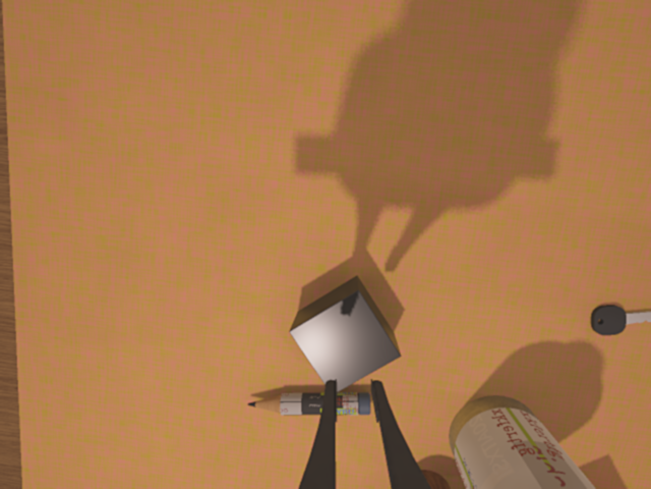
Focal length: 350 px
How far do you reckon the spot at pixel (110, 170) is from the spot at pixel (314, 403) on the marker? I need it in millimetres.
Around 221 millimeters, point to point.
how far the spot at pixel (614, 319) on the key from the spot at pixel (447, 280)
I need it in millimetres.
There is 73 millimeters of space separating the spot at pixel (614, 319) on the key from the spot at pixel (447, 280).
It's 73 millimeters, as stated.
